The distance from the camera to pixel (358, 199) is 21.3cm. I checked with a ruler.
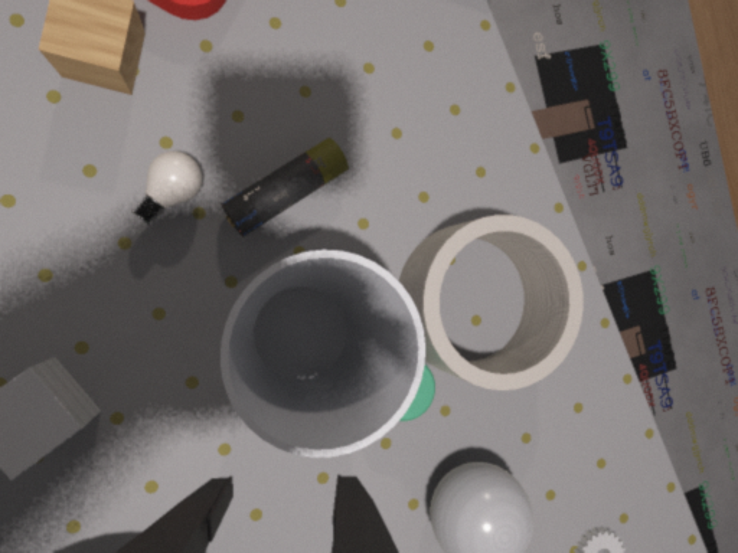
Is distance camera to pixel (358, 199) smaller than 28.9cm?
Yes
